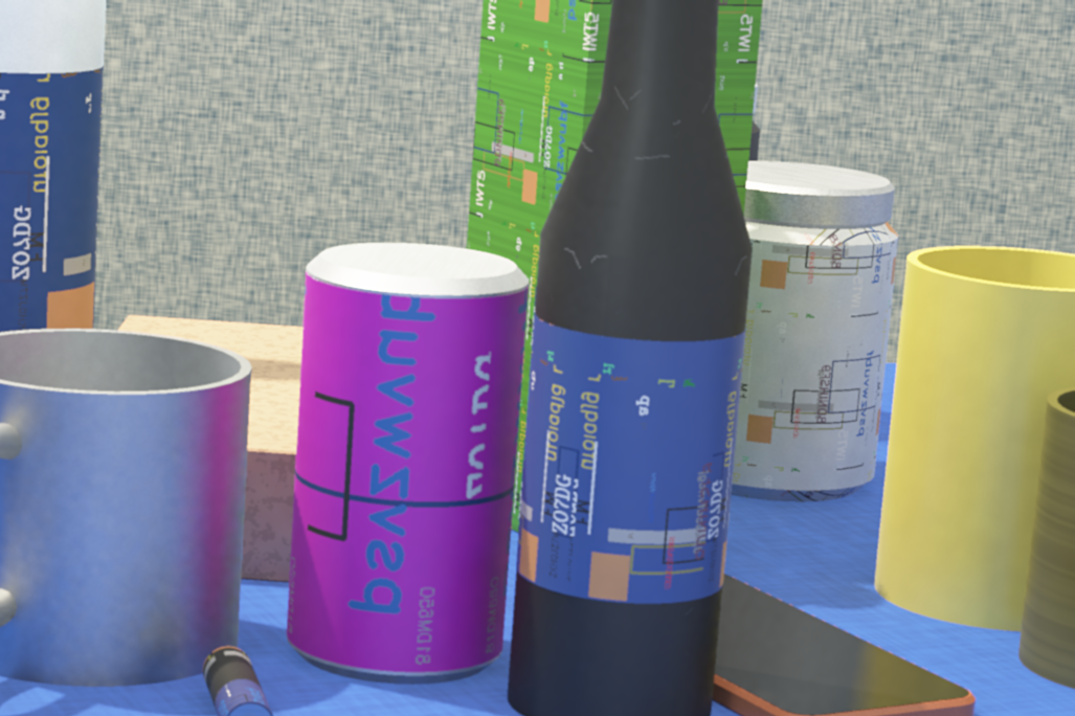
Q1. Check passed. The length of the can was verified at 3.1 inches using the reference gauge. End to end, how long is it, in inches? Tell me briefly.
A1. 3.1 inches.

